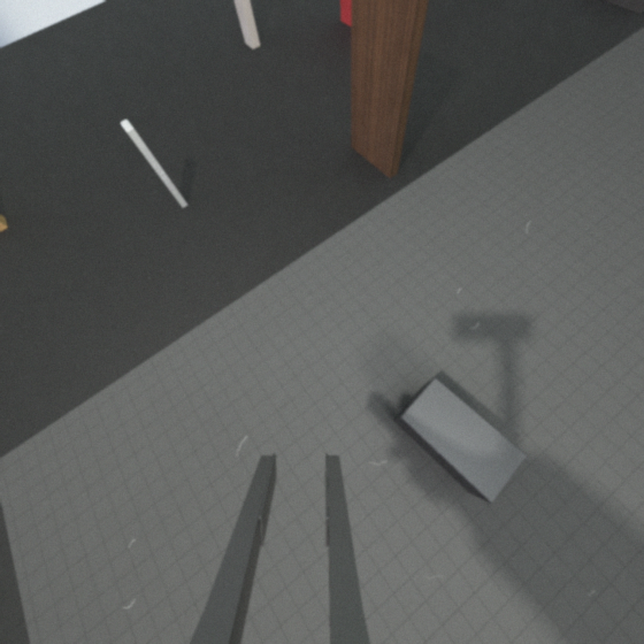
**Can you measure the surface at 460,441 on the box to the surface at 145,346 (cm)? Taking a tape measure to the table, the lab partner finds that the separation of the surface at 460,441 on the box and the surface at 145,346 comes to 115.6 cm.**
115.6

